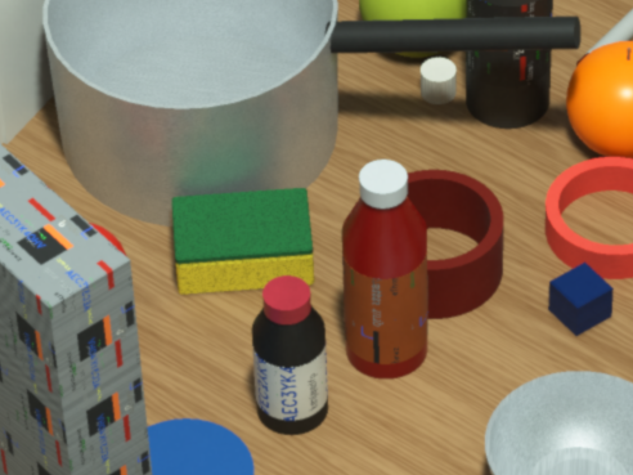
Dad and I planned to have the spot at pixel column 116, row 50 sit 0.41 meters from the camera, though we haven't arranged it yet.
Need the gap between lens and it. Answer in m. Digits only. 2.37
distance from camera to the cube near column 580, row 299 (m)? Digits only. 2.16
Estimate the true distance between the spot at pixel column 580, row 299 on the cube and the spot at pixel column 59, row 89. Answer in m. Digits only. 0.38
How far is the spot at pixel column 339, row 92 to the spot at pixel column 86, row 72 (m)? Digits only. 0.18
